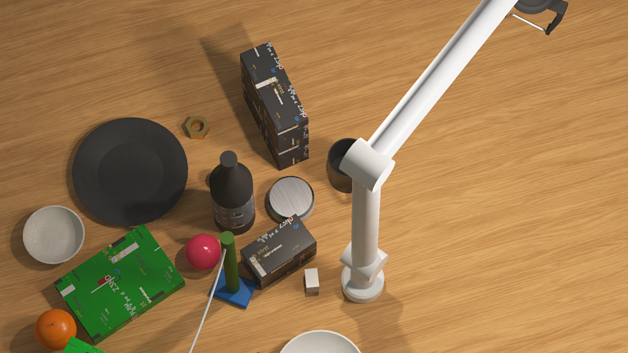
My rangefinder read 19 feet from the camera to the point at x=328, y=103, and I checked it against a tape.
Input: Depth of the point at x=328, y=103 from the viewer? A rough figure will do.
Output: 19 feet
